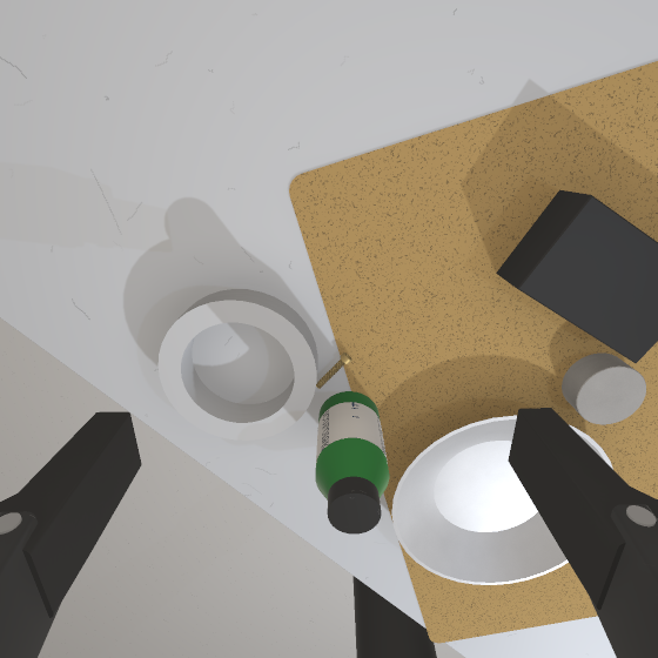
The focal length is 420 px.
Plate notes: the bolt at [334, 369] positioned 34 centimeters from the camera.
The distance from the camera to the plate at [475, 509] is 40 centimeters.
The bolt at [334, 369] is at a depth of 34 centimeters.
